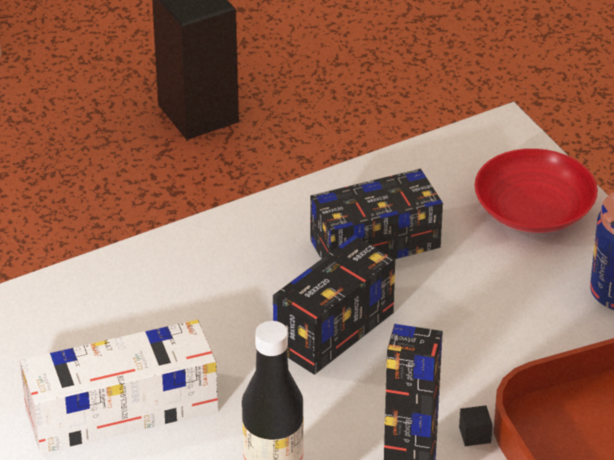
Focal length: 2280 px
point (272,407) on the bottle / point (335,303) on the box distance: 0.8ft
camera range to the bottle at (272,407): 7.2ft
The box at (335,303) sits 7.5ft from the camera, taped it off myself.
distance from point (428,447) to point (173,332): 0.9ft
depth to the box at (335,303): 7.5ft
